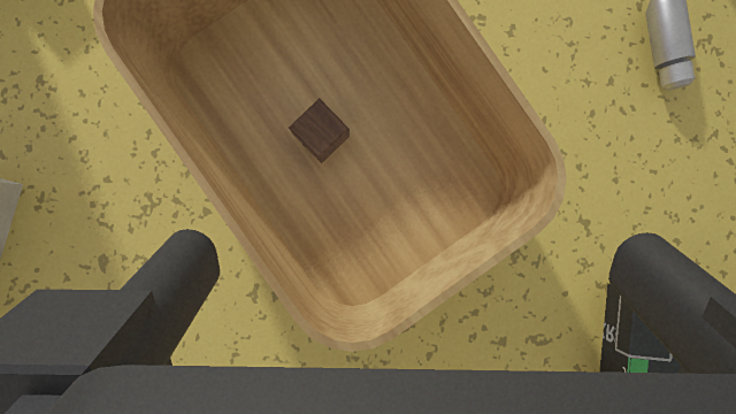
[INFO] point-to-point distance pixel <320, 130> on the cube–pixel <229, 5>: 8.9 centimeters
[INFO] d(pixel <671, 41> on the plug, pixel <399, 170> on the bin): 16.3 centimeters
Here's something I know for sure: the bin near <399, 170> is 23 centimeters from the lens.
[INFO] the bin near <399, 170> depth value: 23 centimeters
